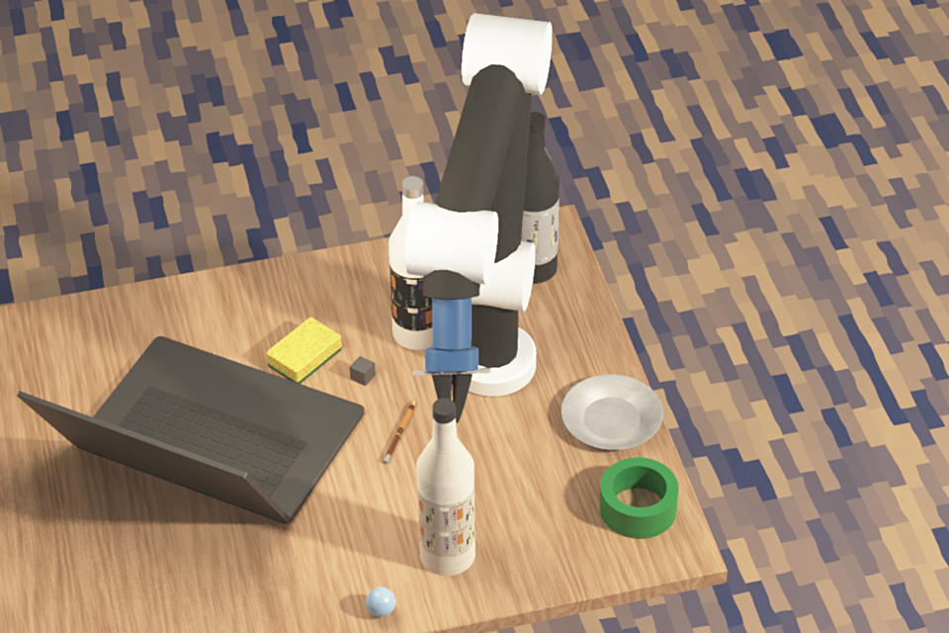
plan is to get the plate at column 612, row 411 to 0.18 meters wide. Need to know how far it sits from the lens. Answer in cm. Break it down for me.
Physical size ≈ 14.6 cm
Opposite edges: (561, 411), (662, 411)
Size in pixels = 662 - 561 = 101 px
Focal length ≈ 2320 px
Depth = focal length · physical size / size in pixels = 2320 · 14.6 / 101 = 335.4 cm
